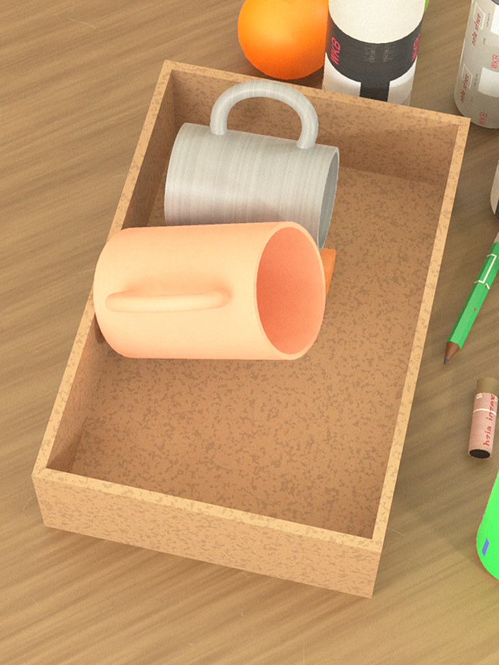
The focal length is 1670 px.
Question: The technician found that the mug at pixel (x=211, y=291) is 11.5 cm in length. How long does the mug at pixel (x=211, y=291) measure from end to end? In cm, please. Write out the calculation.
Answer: Physical size = 11.5 cm, as given
No estimate is needed, so the answer is 11.5 cm.
